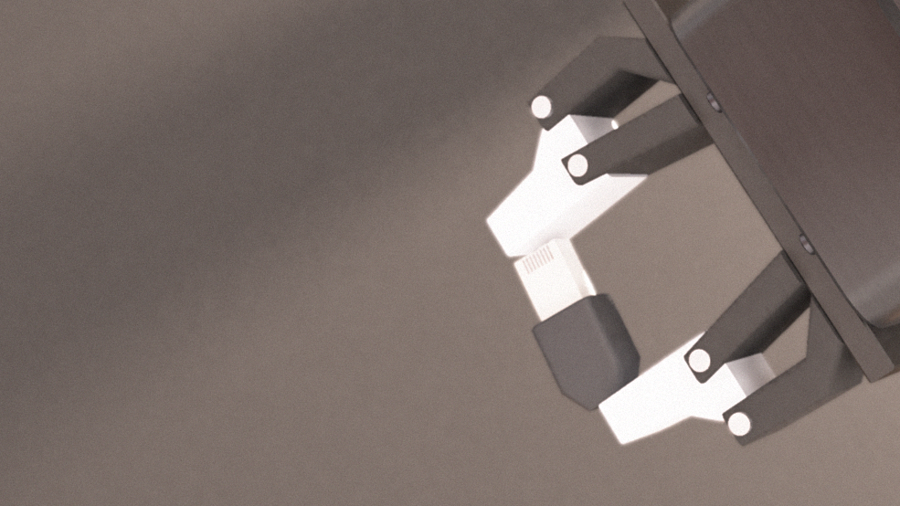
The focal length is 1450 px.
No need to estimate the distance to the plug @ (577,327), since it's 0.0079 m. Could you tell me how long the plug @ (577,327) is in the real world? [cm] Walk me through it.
0.0079 m can't be right, so I'll go by the picture.
Depth: about 31.5 cm
Endpoints: (539, 248), (611, 395)
Size in the image = sqrt((611 - 539)^2 + (395 - 248)^2) = 164 px
True size = depth * size in the image / focal length = 31.5 * 164 / 1450 = 3.6 cm
